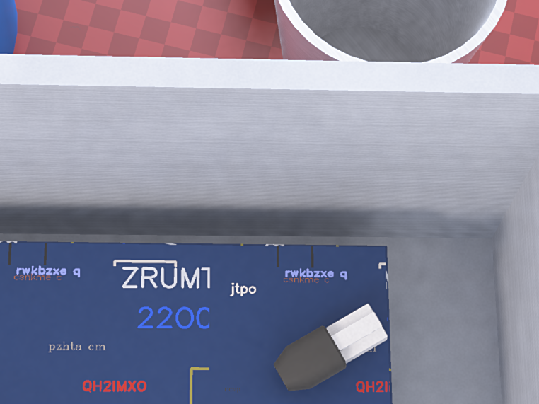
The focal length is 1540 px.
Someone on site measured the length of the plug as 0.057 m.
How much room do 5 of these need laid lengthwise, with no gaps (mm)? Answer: 285
